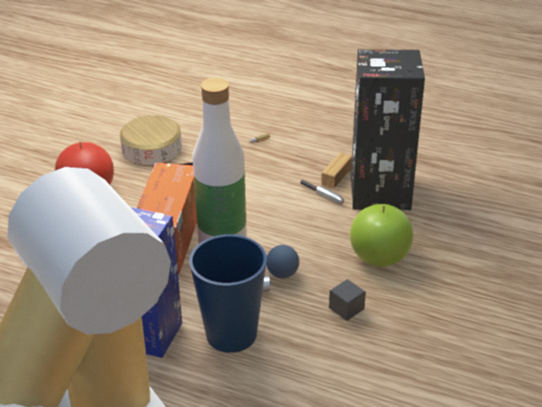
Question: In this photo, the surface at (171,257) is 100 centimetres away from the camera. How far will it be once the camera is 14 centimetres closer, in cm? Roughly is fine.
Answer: 86

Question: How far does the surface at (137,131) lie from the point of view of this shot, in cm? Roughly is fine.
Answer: 133

